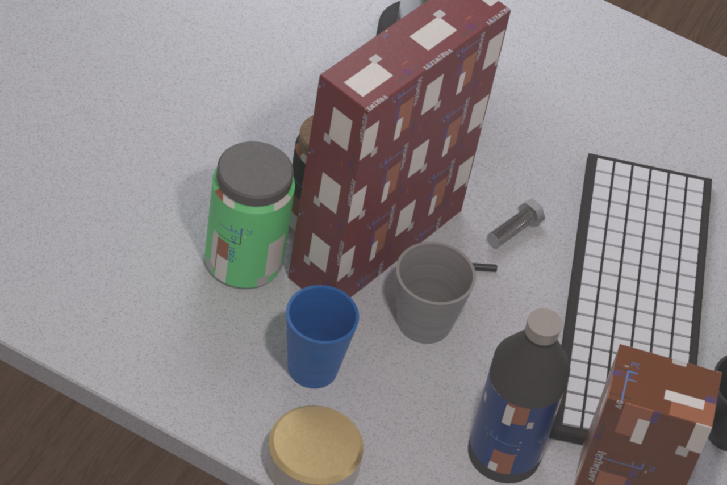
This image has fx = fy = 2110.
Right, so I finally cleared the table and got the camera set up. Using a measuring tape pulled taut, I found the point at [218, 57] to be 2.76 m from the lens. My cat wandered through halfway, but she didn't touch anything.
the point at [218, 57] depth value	2.76 m.
